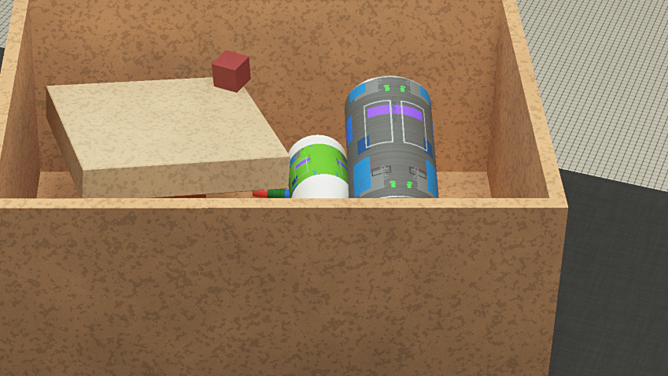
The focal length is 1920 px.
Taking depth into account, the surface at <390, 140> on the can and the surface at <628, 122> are 2.1 metres apart.
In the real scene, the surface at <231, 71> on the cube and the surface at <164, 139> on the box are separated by 0.1 metres, point to point.
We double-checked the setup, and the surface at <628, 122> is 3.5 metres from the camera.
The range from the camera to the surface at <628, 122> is 3.5 metres.
